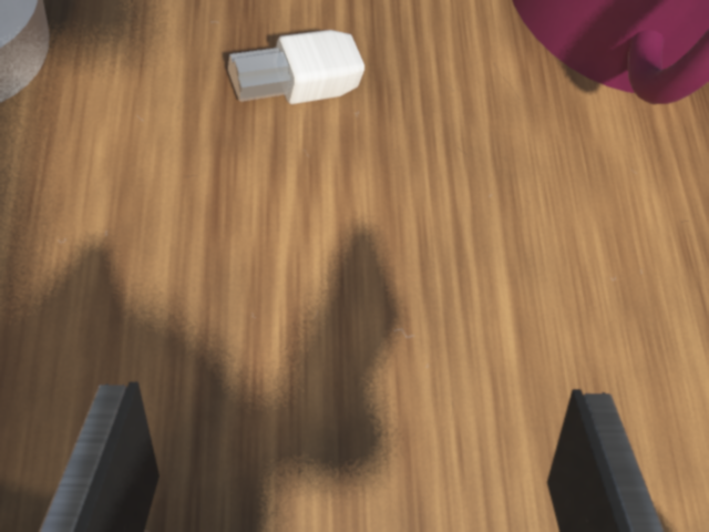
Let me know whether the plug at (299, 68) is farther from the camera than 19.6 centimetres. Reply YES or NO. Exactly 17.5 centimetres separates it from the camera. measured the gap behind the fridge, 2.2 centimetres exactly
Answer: NO
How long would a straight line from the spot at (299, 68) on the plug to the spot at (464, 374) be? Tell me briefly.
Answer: 8.3 centimetres
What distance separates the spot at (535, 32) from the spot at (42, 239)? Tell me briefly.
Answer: Straight line: 15 centimetres.
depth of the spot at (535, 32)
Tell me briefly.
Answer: That's 21.4 centimetres.
